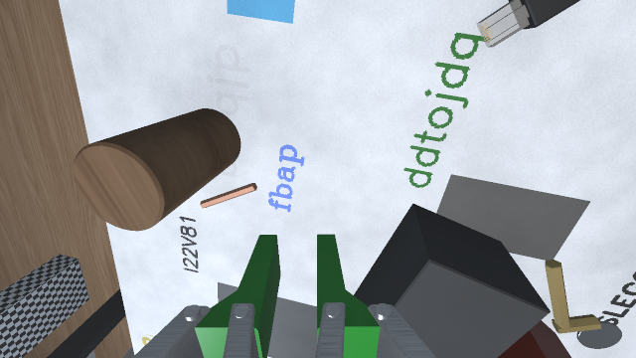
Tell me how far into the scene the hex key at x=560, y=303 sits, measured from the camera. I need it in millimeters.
168

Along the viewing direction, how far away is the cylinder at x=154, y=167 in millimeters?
102

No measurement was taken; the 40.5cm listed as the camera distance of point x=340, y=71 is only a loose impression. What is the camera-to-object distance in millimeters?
143

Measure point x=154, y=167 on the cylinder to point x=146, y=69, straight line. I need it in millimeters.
91

